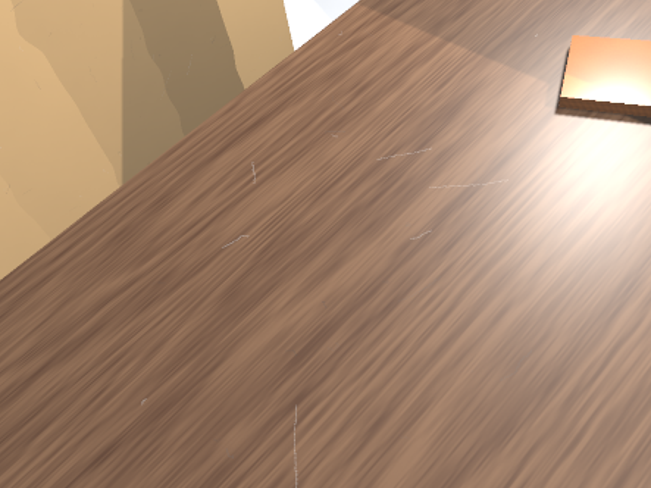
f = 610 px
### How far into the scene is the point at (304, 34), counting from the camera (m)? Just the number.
1.382

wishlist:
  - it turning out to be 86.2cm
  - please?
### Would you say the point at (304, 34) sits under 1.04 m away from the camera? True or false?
False

